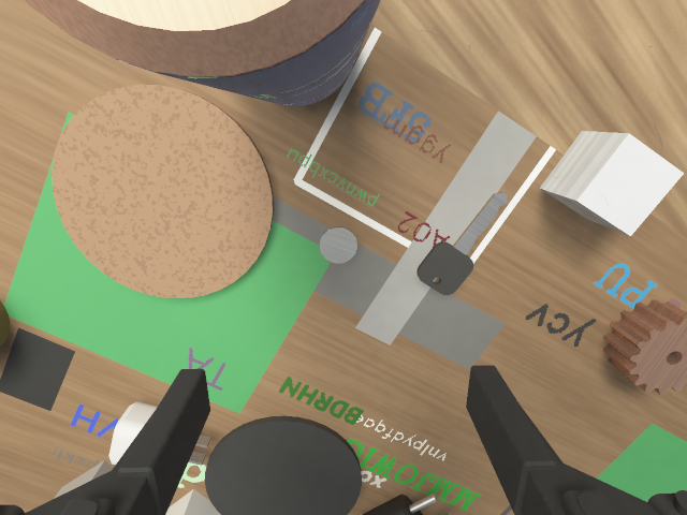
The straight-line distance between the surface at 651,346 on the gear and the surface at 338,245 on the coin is 16 cm.
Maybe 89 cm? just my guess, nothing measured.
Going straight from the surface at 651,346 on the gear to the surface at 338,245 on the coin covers 16 cm.
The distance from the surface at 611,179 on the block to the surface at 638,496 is 23 cm.
